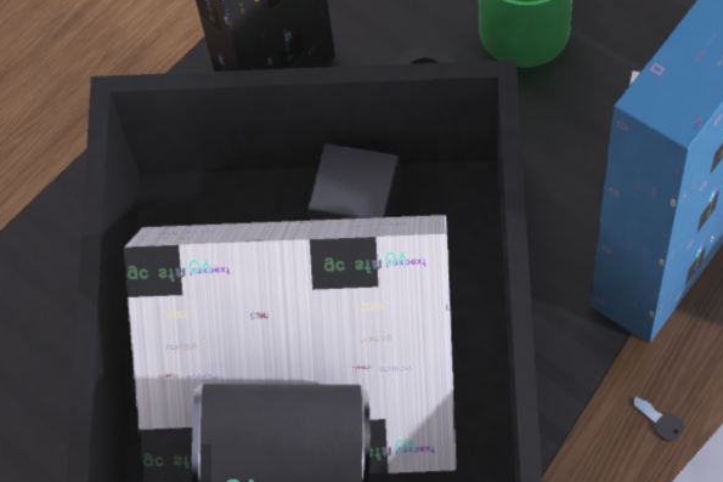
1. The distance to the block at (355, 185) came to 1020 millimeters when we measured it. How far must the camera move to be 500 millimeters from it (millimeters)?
It works out to 520 millimeters.
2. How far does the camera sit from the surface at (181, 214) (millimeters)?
The range from the camera to the surface at (181, 214) is 1069 millimeters.
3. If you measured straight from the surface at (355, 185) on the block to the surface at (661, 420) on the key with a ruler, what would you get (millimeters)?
In the real scene, the surface at (355, 185) on the block and the surface at (661, 420) on the key are separated by 221 millimeters, point to point.
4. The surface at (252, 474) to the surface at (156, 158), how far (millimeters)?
Between the surface at (252, 474) and the surface at (156, 158), the distance is 262 millimeters.
